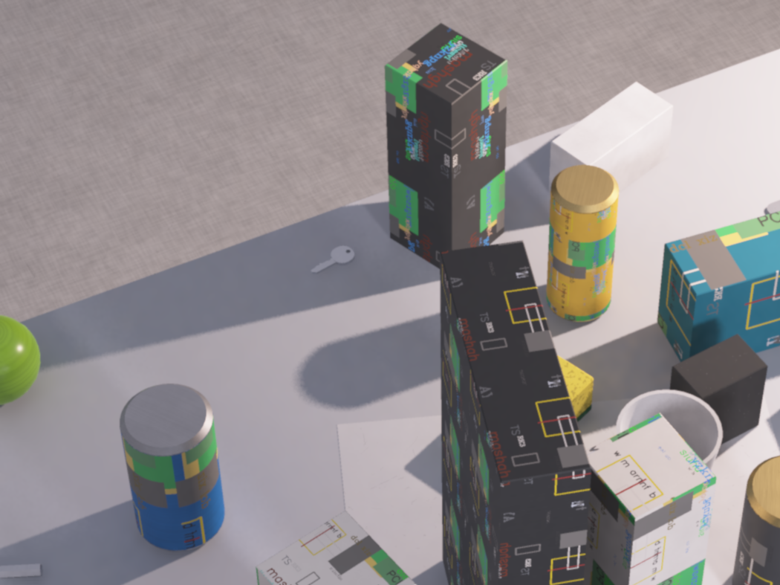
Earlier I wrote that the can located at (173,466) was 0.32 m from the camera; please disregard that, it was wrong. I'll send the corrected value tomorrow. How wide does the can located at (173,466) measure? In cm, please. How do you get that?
Distance from the camera ≈ 163.9 cm
Endpoints: (127, 473), (218, 461)
Size in pixels = √((218 - 127)² + (473 - 461)²) = 92 px
Focal length ≈ 2280 px
Physical size = distance from the camera × size in pixels / focal length = 163.9 × 92 / 2280 = 6.6 cm
